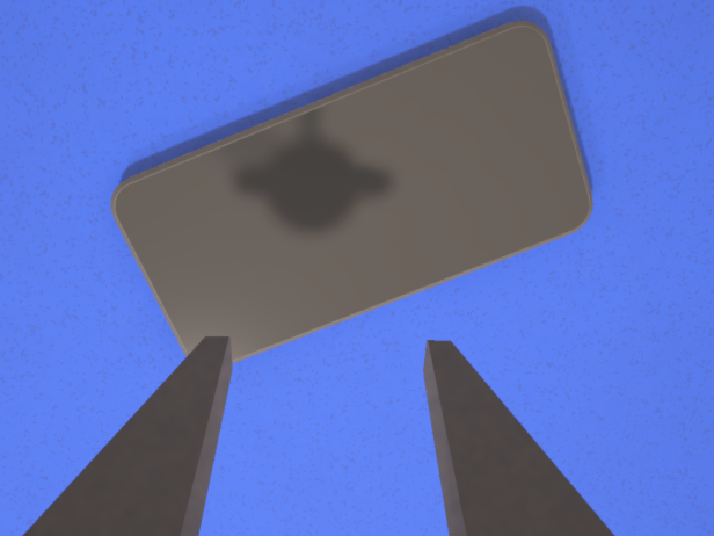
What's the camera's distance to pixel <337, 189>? 22.4cm.
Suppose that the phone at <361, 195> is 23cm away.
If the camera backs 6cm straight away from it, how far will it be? It works out to 29cm.
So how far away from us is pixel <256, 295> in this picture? The camera is 23.9cm from pixel <256, 295>.
